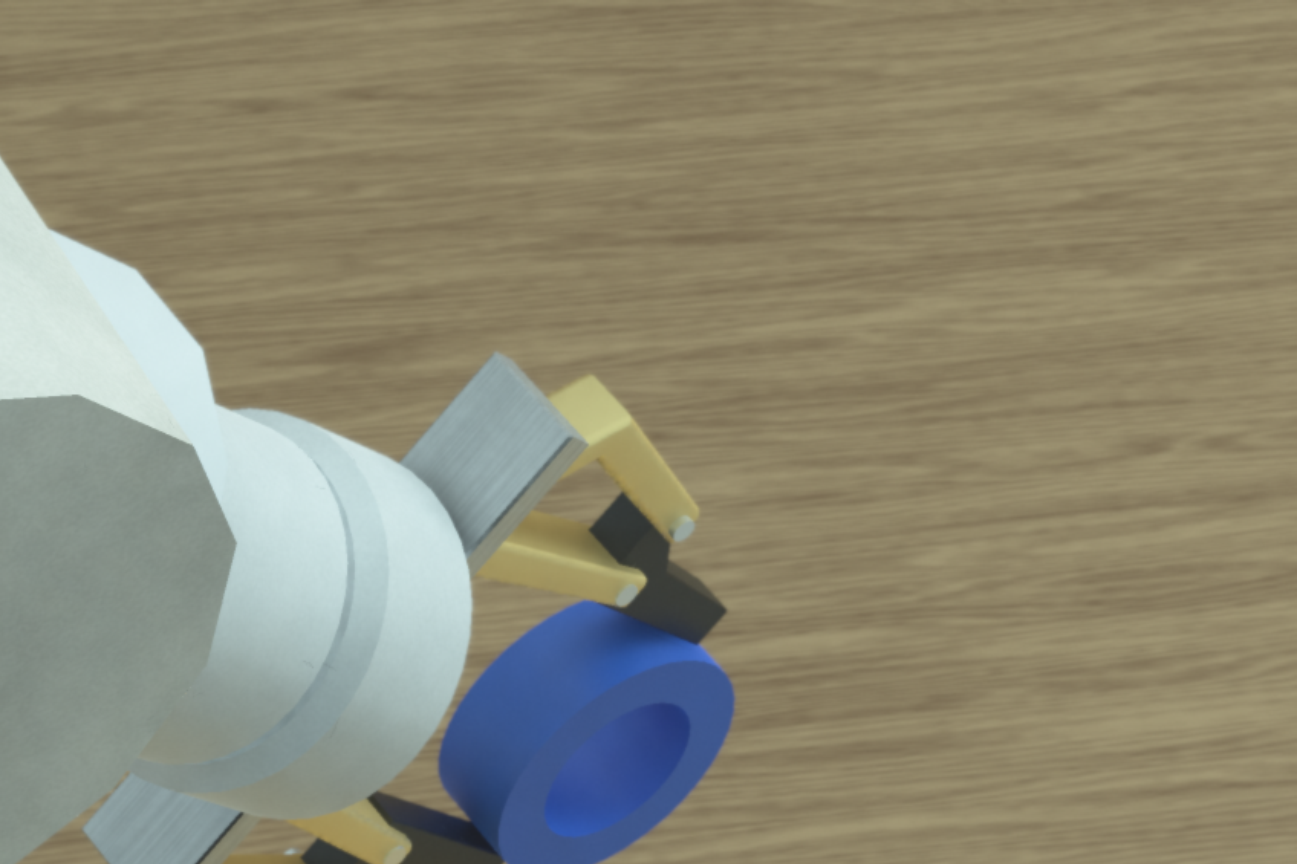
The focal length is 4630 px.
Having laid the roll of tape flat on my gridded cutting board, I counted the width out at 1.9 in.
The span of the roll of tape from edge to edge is 1.9 in.
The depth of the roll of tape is 31.6 in.
